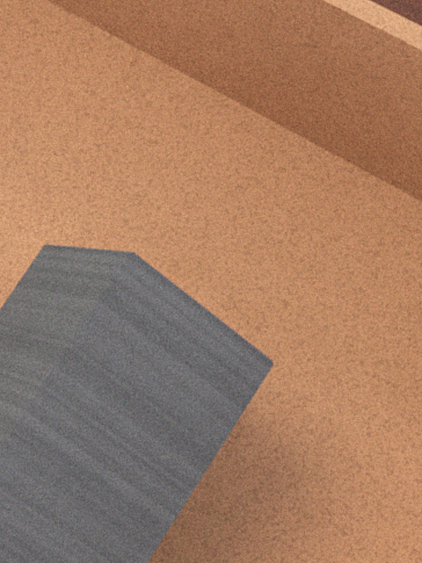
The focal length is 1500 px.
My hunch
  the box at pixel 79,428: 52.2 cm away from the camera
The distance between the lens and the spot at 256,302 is 46.5 cm.
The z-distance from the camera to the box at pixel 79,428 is 35.5 cm.
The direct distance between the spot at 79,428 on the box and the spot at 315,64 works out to 15.6 cm.
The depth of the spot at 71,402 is 35.3 cm.
